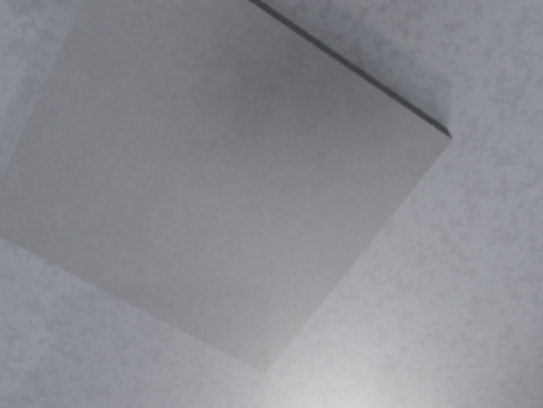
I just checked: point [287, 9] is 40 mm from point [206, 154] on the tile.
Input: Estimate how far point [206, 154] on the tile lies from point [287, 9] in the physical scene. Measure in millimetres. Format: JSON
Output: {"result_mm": 40}
